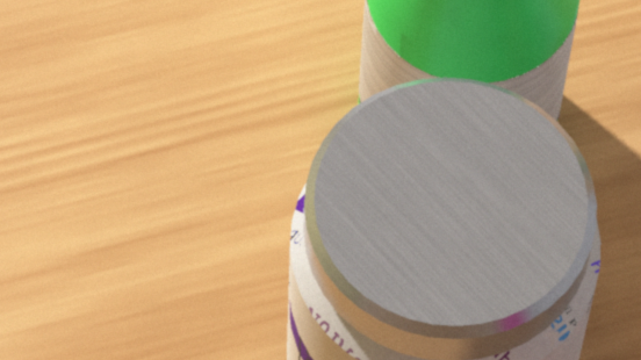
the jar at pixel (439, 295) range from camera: 638mm.
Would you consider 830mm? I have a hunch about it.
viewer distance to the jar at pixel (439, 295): 638mm.
